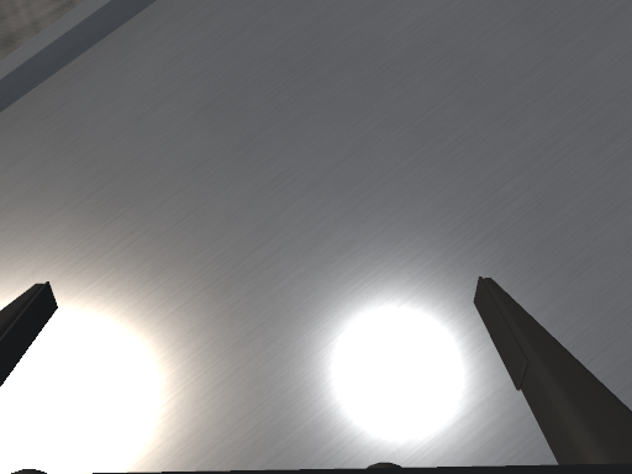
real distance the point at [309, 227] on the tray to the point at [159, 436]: 6.5 cm
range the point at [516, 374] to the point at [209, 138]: 10.3 cm
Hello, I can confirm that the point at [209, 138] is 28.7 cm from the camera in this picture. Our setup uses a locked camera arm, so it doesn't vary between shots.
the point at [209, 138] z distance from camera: 28.7 cm
